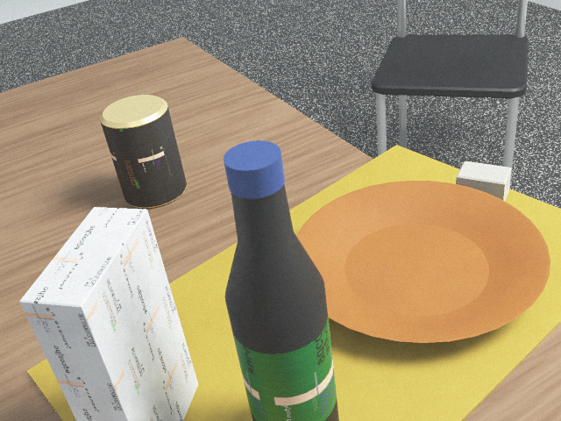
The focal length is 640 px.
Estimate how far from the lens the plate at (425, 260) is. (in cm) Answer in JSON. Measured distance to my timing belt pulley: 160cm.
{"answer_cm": 58.9}
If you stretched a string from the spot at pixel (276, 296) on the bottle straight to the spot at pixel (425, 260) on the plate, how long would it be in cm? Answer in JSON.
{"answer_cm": 27.2}
